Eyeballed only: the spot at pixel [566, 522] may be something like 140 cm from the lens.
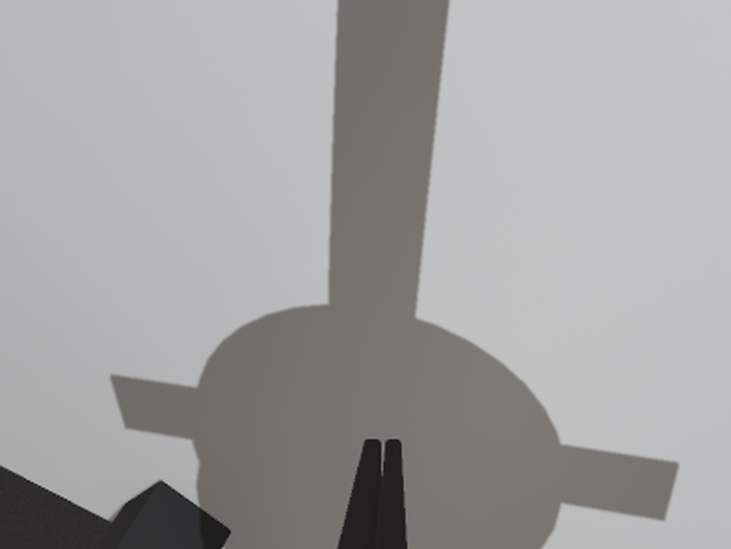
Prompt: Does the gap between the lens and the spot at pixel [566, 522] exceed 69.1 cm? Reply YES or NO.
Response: NO

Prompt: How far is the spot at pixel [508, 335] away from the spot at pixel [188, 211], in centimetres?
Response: About 7 cm, straight-line.

